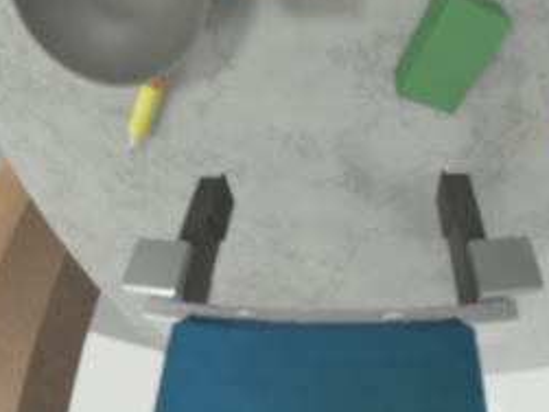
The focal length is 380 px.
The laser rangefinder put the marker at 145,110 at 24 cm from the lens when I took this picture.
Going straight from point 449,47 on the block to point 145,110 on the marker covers 19 cm.
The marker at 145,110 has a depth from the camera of 24 cm.
